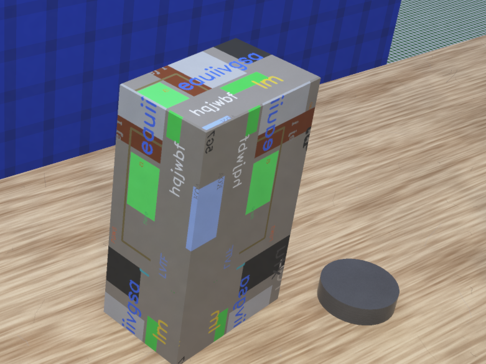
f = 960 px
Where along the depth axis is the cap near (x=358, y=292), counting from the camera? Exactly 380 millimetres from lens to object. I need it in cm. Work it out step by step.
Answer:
Depth ≈ 38.0 cm (as stated)
There's nothing to calculate: the depth is 38.0 cm.
